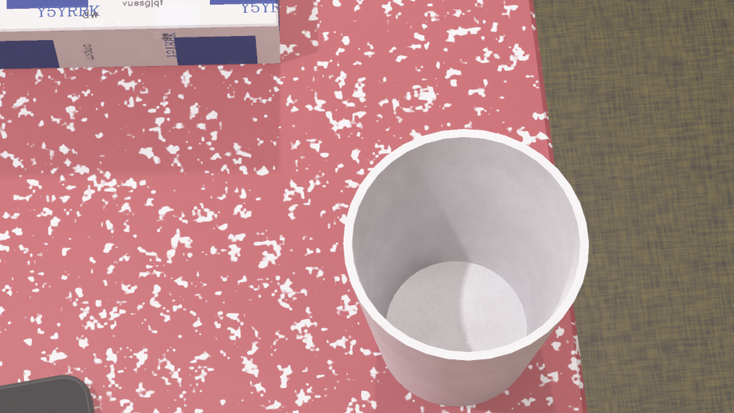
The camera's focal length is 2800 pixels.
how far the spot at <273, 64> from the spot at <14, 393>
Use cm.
16.8
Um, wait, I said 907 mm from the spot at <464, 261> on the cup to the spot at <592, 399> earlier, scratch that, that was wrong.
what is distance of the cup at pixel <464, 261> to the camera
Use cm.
107.7
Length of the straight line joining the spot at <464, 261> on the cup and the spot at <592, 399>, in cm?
96.6
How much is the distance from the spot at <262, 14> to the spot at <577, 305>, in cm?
100.5
